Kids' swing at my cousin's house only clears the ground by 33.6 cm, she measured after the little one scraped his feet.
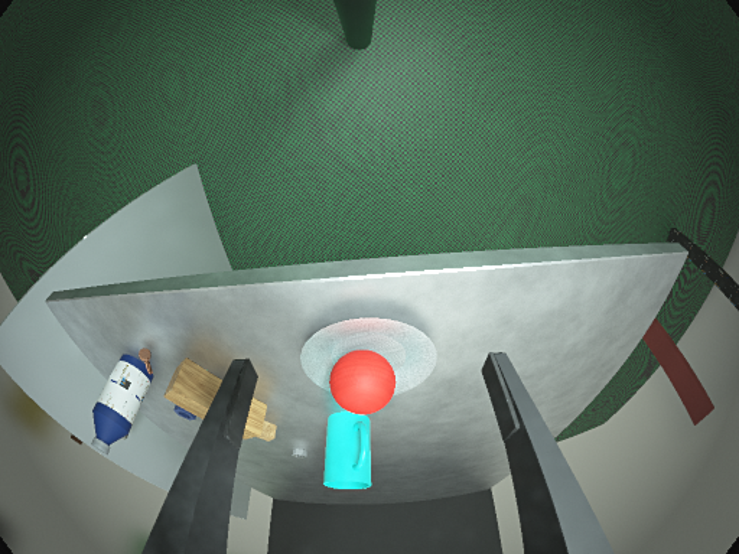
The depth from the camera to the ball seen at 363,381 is 23.8 cm.
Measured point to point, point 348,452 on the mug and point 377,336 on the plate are 19.2 cm apart.
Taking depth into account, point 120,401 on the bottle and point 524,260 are 54.7 cm apart.
